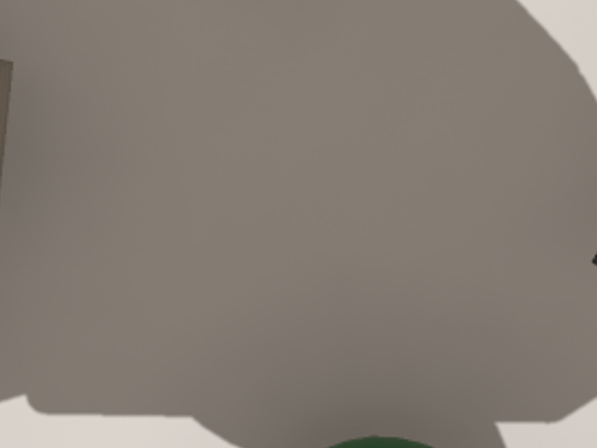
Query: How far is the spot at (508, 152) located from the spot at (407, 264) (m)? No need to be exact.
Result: 0.03 m.
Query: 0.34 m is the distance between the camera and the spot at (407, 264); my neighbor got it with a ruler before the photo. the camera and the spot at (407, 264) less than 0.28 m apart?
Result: No.
